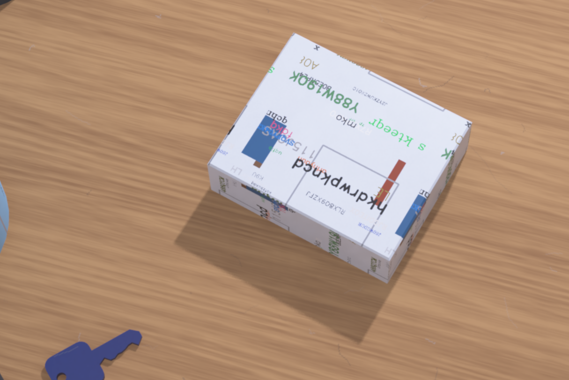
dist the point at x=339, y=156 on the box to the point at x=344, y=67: 4 centimeters
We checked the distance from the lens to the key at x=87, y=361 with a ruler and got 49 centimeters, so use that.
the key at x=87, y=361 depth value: 49 centimeters
